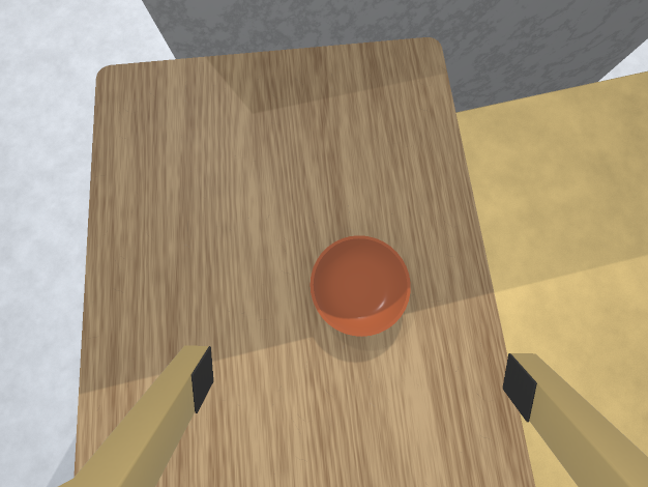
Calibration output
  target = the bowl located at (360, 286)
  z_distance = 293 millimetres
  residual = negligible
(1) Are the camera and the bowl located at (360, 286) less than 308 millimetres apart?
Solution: Yes.
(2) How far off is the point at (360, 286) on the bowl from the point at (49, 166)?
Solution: ~1081 millimetres.
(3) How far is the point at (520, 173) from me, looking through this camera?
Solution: ~320 millimetres.
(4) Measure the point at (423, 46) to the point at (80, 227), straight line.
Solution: ~969 millimetres.
